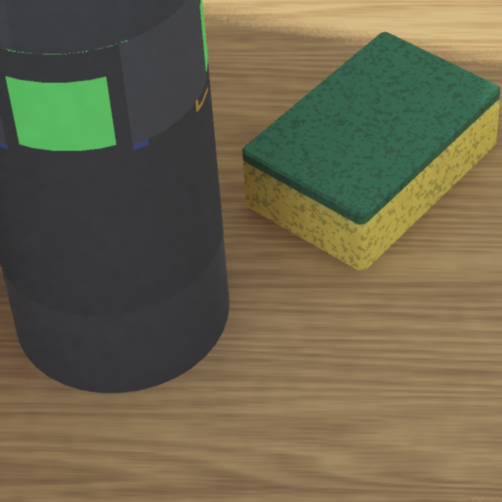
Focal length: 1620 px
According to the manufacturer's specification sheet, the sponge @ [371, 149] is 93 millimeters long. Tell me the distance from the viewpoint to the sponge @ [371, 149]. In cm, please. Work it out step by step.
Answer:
Physical span ≈ 9.3 cm, as given
Endpoints: (284, 228), (454, 64)
Span in pixels = sqrt((454 - 284)^2 + (228 - 64)^2) = 236 px
Distance from the camera = focal length * physical span / span in pixels = 1620 * 9.3 / 236 = 63.8 cm
